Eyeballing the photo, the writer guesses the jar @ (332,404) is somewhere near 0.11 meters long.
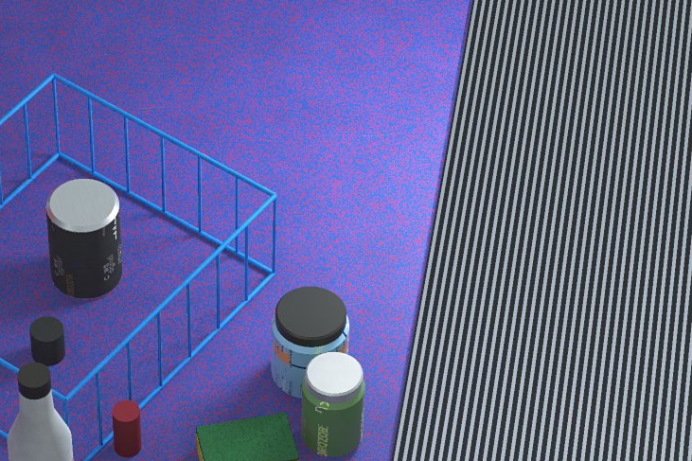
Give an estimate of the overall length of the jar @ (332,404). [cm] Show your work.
Depth ≈ 278.2 cm
Edge pixels: (331, 456), (334, 352)
Apparent span = √((334 - 331)² + (456 - 352)²) = 104 px
Focal length ≈ 2860 px
Real span = depth · apparent span / focal length = 278.2 · 104 / 2860 = 10.1 cm
